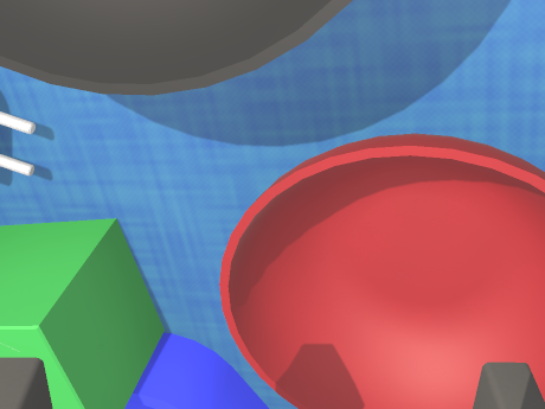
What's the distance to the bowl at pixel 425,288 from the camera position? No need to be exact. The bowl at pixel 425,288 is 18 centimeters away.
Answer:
18 centimeters
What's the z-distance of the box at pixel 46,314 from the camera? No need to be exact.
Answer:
~16 centimeters
